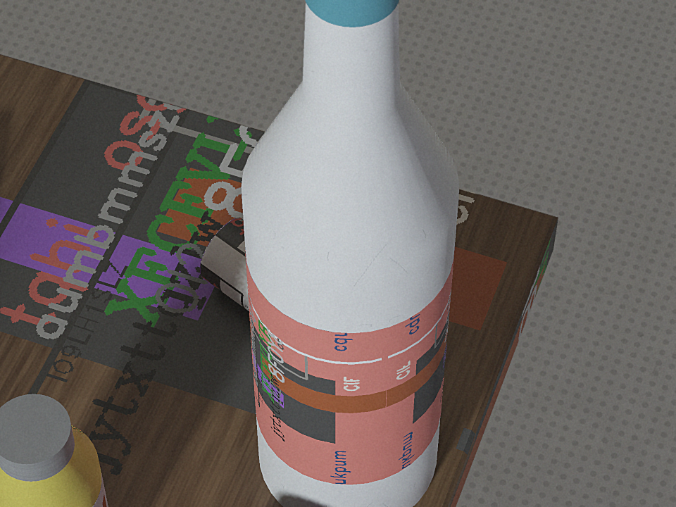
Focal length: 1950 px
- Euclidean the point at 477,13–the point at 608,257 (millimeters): 292
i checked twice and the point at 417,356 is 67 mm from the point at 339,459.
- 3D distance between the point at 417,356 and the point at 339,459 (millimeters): 67
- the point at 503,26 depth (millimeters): 1775
